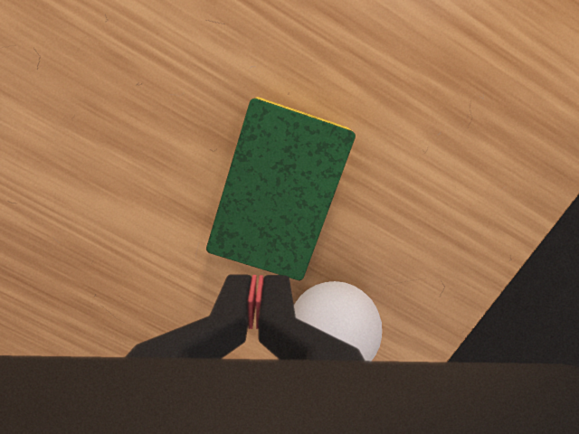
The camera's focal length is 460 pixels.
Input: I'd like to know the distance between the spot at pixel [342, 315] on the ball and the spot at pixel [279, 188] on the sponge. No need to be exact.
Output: 8 cm
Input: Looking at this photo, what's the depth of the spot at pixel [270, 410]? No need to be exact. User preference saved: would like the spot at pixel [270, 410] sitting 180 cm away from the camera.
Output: 8 cm
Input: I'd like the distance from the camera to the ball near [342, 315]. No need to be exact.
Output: 27 cm
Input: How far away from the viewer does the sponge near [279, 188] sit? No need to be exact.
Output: 27 cm
